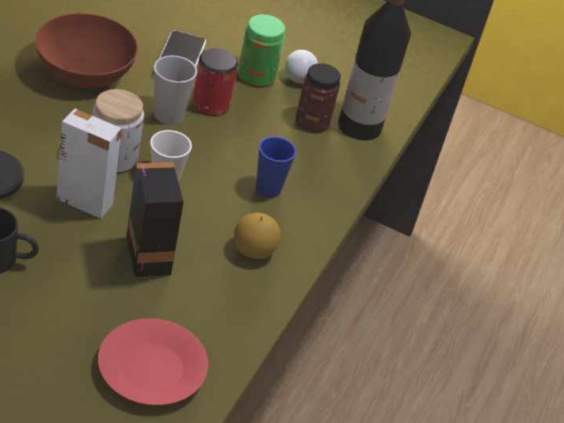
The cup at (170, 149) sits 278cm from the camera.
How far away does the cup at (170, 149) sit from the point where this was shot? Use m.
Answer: 2.78 m.
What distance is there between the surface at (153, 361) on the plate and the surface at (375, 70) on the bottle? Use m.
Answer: Approximately 0.89 m.
